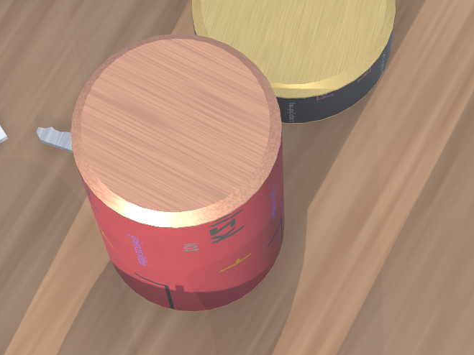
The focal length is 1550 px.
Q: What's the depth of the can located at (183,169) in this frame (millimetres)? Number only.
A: 533
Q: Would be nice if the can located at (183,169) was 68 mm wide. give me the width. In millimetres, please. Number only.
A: 73
